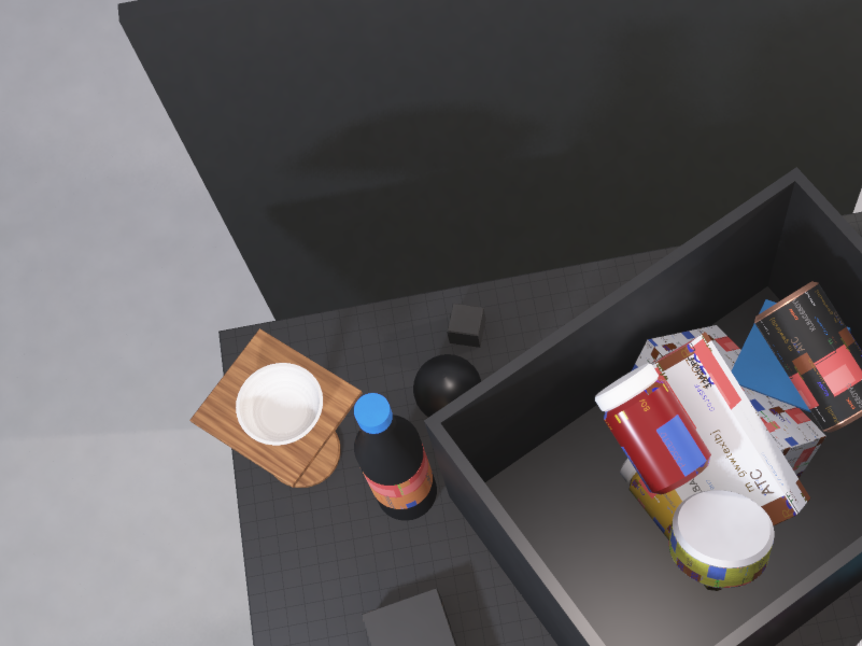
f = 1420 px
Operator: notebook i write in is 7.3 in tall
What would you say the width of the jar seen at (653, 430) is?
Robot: 2.3 in
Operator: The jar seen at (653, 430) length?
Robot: 4 in
